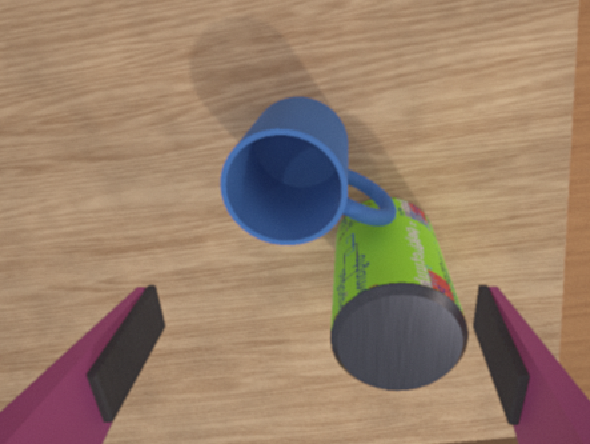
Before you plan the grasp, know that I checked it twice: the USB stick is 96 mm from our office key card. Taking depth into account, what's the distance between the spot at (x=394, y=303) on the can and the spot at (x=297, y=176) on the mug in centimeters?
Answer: 12.4 cm
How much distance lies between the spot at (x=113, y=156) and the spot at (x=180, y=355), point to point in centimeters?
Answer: 18.8 cm
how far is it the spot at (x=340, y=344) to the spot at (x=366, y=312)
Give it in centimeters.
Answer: 2.5 cm
